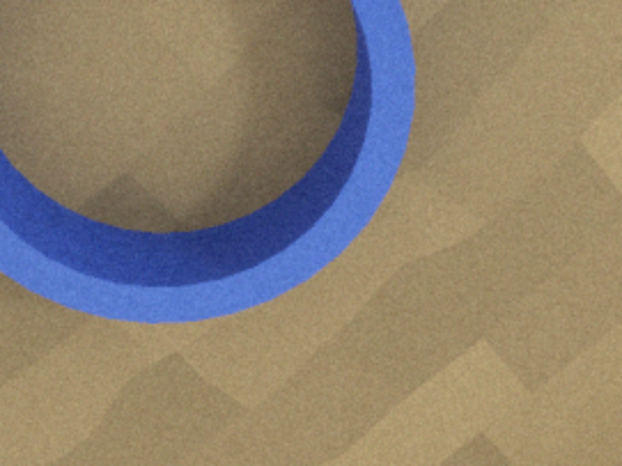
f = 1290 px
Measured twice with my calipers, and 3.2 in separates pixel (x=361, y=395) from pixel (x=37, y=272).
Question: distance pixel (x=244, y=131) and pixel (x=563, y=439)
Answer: 4 in

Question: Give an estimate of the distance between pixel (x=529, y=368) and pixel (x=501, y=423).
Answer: 0.6 in

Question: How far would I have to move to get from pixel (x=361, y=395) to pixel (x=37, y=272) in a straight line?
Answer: 3.2 in

